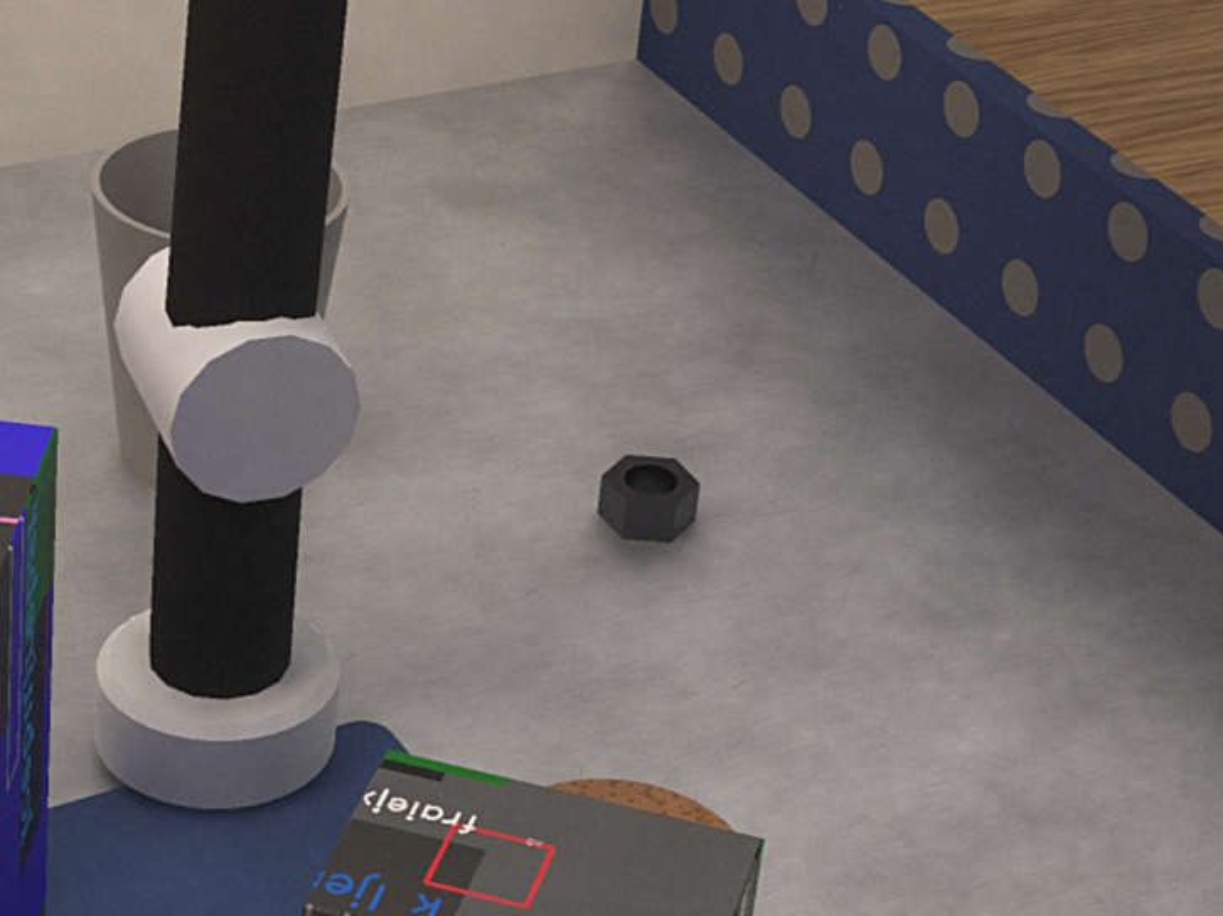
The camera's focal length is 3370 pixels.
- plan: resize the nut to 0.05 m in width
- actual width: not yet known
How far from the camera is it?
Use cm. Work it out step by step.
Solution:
Physical size: about 3.6 cm
Edges: (600, 494), (696, 503)
Size in the image = sqrt((696 - 600)^2 + (503 - 494)^2) = 96 px
Depth = focal length * physical size / size in the image = 3370 * 3.6 / 96 = 126.4 cm
